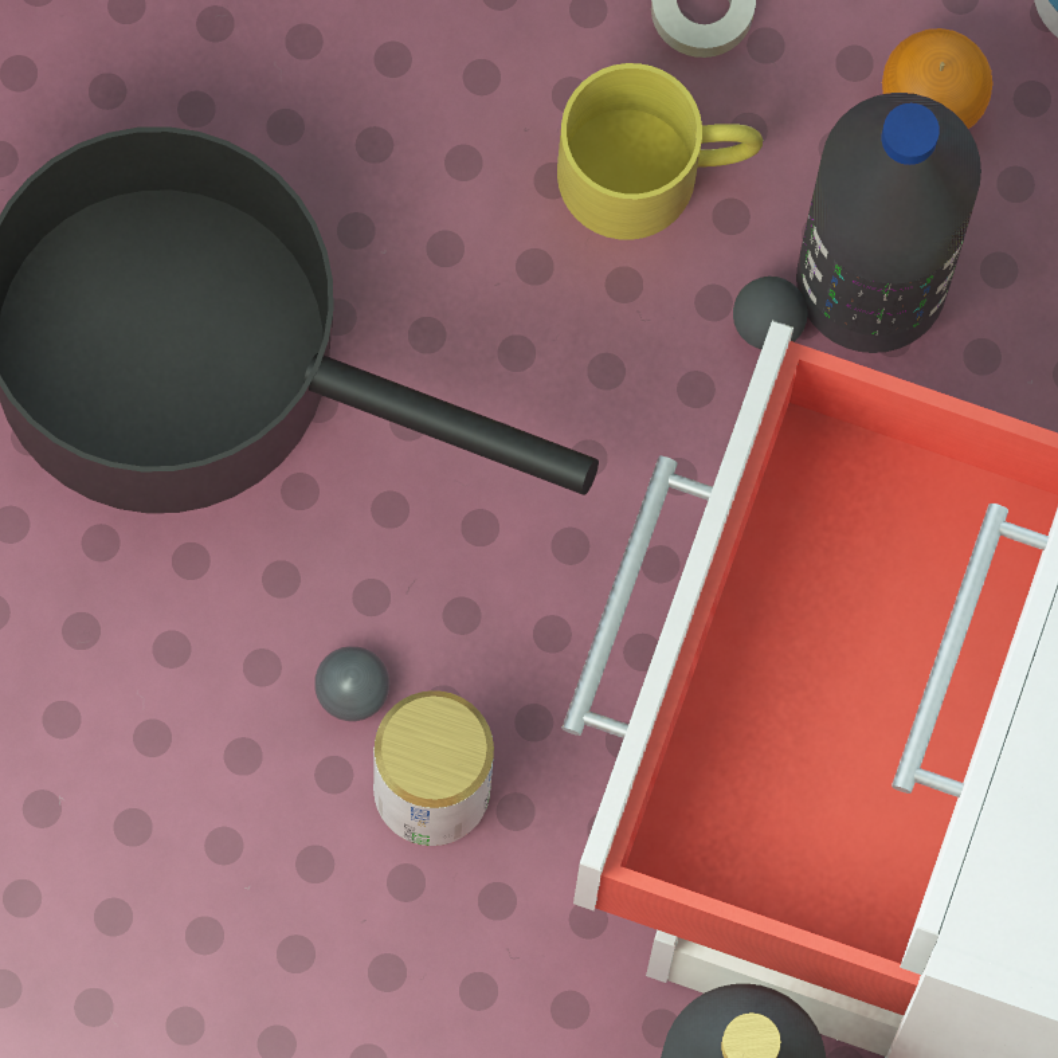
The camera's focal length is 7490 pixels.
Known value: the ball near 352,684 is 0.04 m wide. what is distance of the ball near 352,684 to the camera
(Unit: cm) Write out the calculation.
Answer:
True span = 4.0 cm (your figure)
Edge pixels: (314, 683), (388, 683)
Span in pixels = 388 - 314 = 74 px
Depth = focal length * true span / span in pixels = 7490 * 4.0 / 74 = 404.9 cm
